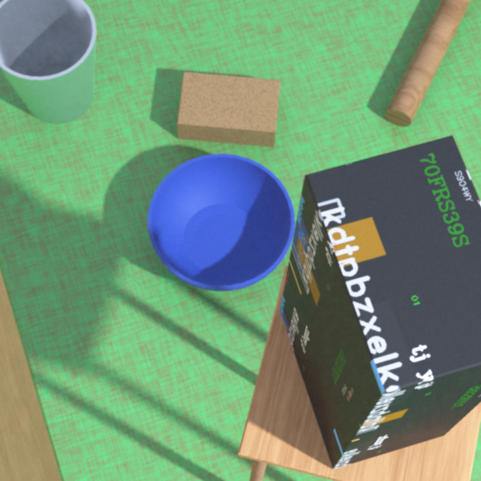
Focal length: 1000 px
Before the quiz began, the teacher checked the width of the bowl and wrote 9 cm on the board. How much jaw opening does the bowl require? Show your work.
True span ≈ 9.0 cm (your figure)
There's nothing to calculate: the width is 9.0 cm.
